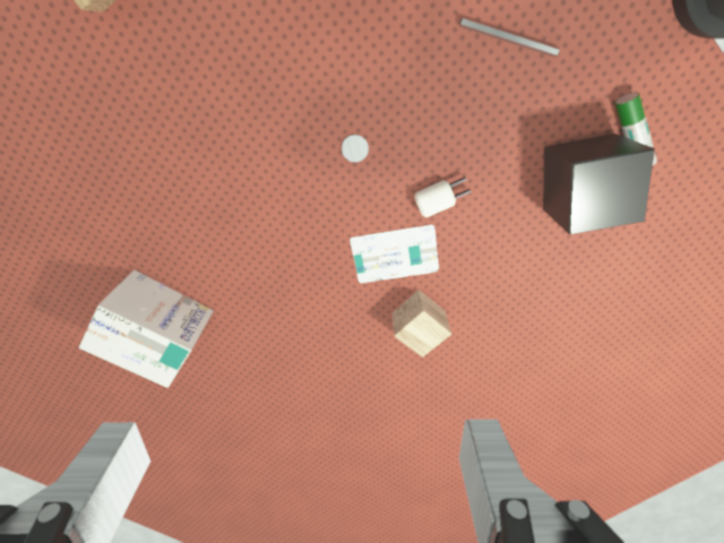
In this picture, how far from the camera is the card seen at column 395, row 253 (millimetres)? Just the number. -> 436
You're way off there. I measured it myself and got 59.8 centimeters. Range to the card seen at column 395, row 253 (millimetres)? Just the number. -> 598
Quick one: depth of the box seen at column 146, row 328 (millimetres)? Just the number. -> 548
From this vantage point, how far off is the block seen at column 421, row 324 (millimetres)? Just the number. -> 588
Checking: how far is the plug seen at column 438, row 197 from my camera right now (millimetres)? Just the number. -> 532
